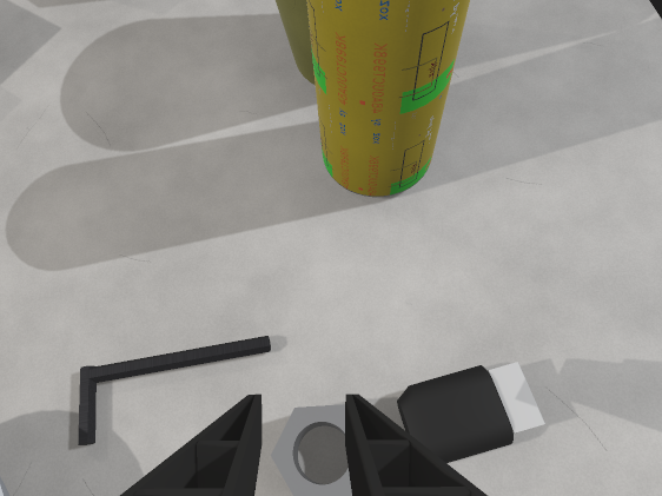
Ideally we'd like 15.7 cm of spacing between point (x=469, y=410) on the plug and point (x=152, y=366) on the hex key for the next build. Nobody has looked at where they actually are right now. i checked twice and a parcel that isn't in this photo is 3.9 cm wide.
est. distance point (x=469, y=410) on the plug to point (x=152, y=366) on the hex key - 12.6 cm
